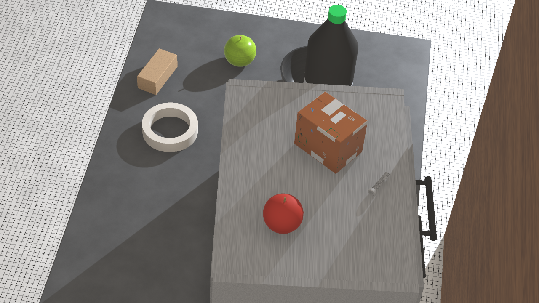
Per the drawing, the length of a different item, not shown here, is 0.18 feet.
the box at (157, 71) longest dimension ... 0.3 feet
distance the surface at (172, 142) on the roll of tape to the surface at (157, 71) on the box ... 0.6 feet
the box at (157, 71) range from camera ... 6.6 feet
